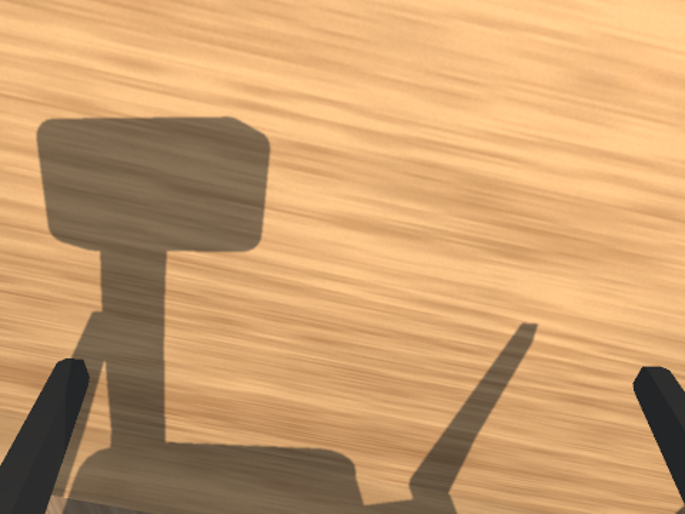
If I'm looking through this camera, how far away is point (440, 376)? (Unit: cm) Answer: 17.6cm.
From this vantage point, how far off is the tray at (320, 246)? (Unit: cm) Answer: 14.9cm.
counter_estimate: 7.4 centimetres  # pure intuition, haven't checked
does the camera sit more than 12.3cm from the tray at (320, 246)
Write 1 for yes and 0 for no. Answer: 1
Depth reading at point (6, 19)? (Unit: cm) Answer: 11.8cm.
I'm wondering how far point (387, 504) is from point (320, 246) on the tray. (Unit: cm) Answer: 10.7cm.
